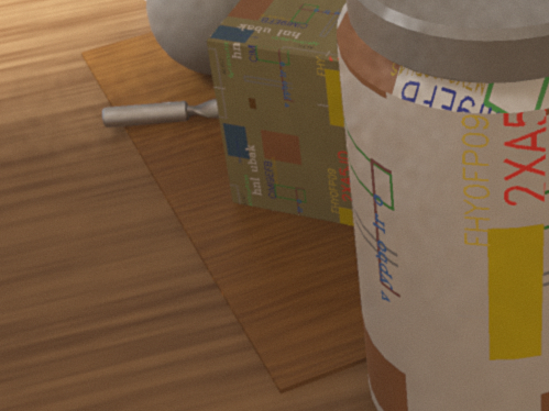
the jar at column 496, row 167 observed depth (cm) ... 34
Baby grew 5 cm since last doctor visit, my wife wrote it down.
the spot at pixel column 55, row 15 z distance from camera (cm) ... 66
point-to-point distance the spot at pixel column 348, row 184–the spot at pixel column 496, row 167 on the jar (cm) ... 16
